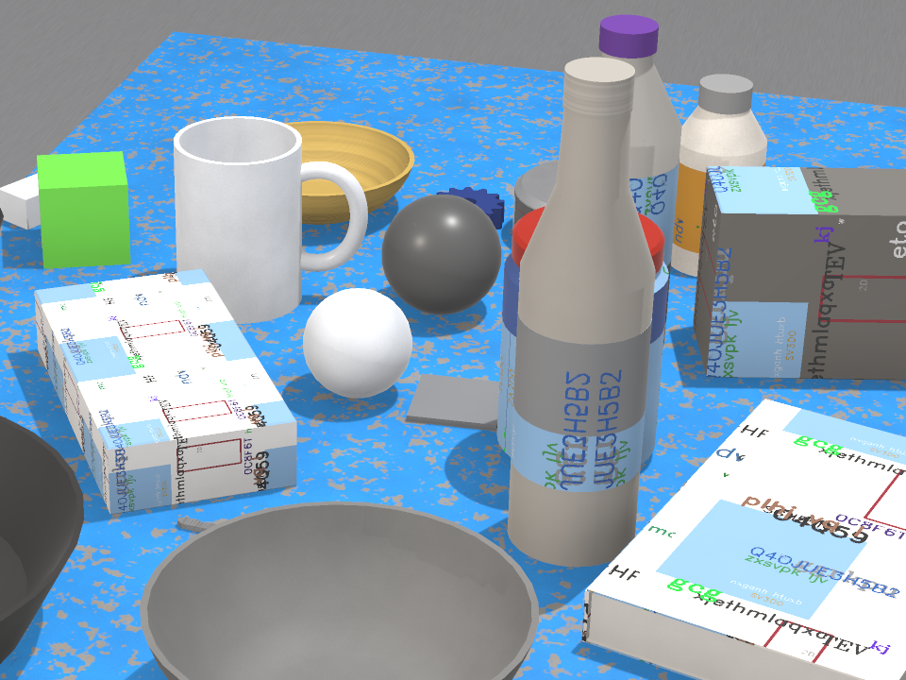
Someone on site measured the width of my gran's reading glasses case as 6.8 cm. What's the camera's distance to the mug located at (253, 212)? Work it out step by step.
True span ≈ 10.5 cm
Opposite edges: (175, 221), (367, 216)
Span in the image = √((367 - 175)² + (221 - 216)²) = 192 px
Focal length ≈ 2310 px
Depth = focal length · true span / span in the image = 2310 · 10.5 / 192 = 126.3 cm
